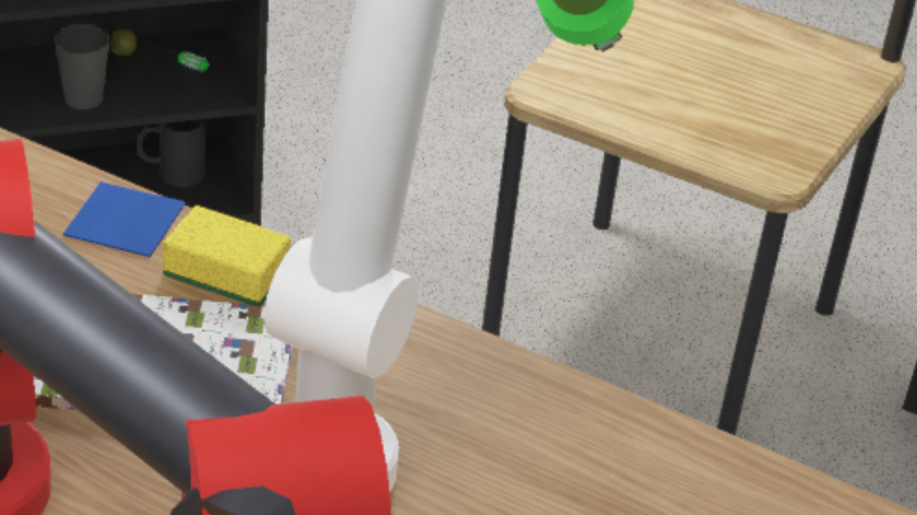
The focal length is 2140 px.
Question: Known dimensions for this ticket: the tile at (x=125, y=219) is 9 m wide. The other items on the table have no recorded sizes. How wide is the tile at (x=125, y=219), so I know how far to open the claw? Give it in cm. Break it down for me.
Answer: 9 m can't be right, so I'll go by the picture.
Distance ≈ 202.3 cm
Edges: (83, 208), (167, 229)
Apparent span = √((167 − 83)² + (229 − 208)²) = 87 px
Physical span = distance × apparent span ÷ focal length = 202.3 × 87 ÷ 2140 = 8.2 cm
